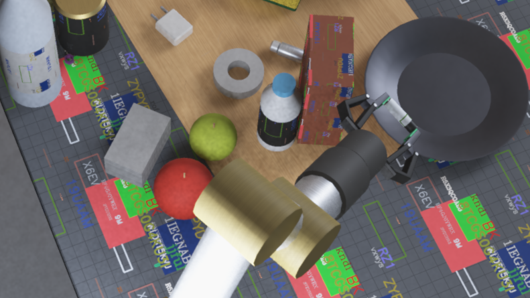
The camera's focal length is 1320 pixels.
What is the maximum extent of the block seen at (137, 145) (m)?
0.1 meters

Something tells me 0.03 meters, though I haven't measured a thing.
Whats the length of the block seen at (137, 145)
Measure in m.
0.1 meters

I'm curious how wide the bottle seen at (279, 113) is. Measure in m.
0.05 meters

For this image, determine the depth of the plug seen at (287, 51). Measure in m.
1.88 meters

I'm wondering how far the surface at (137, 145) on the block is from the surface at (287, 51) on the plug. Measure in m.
0.27 meters

